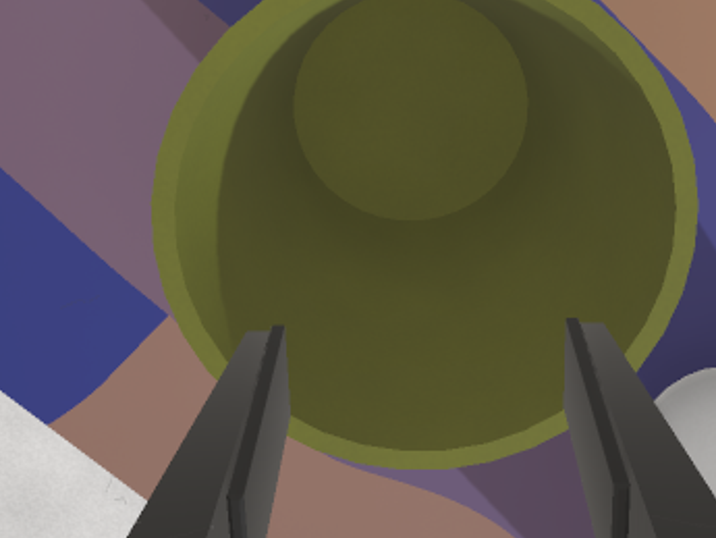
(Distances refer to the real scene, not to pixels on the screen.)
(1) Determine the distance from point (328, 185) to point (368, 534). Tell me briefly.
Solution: 8.1 centimetres or so.
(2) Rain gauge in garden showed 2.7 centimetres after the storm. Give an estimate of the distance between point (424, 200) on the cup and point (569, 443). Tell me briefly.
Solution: Roughly 6.4 centimetres.
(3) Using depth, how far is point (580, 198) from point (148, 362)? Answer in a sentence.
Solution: I'd say 10.1 centimetres.
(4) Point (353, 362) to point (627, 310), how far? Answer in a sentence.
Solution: My estimate is 4.4 centimetres.
